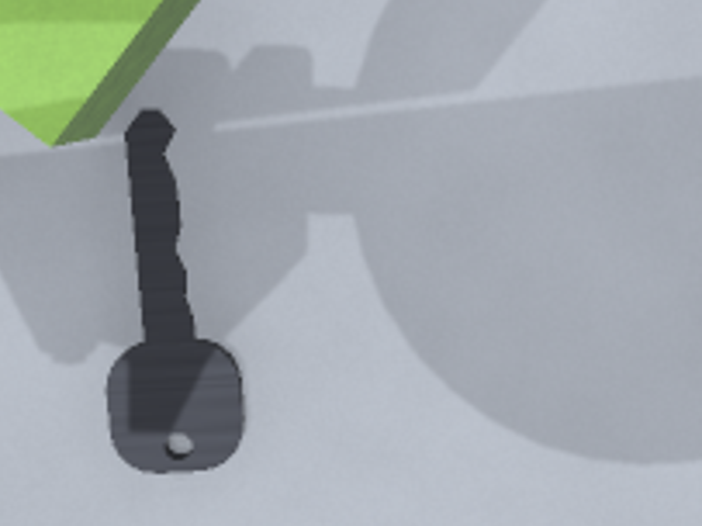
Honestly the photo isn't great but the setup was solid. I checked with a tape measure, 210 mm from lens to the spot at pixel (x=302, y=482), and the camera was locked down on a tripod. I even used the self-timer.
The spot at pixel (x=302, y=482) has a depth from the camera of 210 mm.
